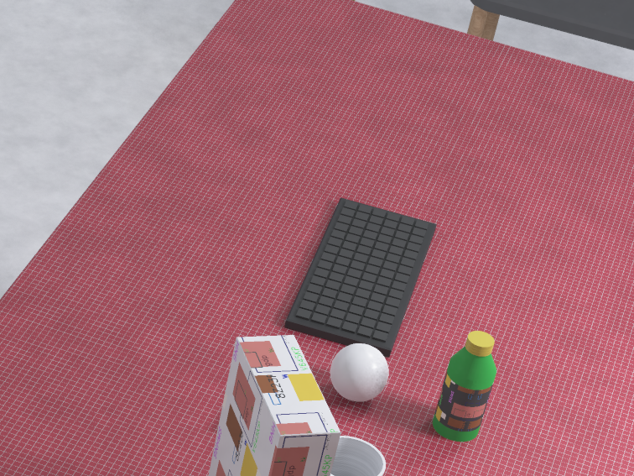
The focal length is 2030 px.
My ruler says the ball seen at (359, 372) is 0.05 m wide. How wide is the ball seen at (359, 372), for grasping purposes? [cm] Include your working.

Real size ≈ 5.0 cm (from the question)
No estimate is needed, so the answer is 5.0 cm.
